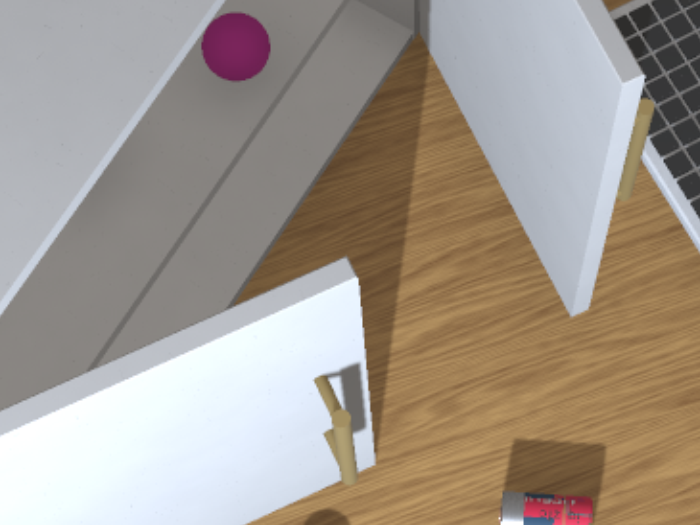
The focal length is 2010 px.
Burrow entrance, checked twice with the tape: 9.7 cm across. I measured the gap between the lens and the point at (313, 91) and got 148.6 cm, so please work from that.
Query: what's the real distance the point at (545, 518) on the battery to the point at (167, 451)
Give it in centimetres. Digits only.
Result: 31.3
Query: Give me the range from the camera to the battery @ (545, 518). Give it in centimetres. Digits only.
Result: 134.9
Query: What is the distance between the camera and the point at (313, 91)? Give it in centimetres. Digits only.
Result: 148.6
